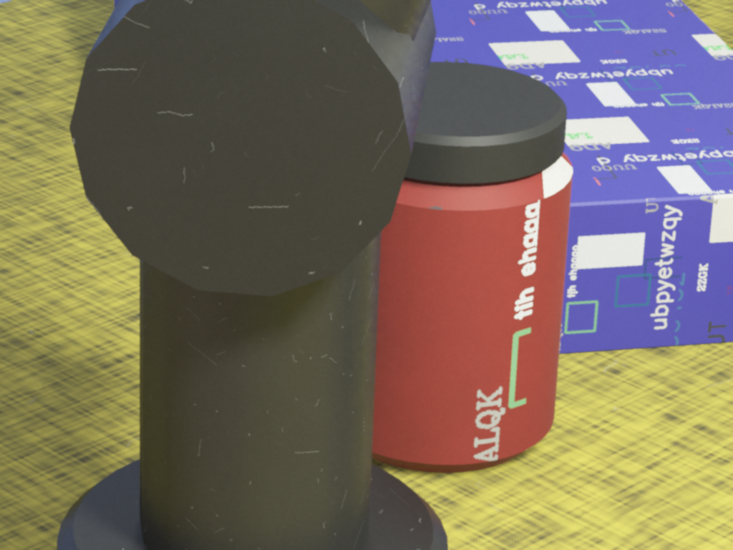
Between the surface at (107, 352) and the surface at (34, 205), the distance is 12.2 centimeters.
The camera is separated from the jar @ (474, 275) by 73 centimeters.
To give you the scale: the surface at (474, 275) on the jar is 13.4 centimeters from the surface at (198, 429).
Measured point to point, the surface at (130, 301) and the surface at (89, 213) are 7.5 centimeters apart.
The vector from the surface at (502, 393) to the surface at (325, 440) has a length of 13.3 centimeters.
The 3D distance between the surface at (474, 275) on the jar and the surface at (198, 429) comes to 13.4 centimeters.
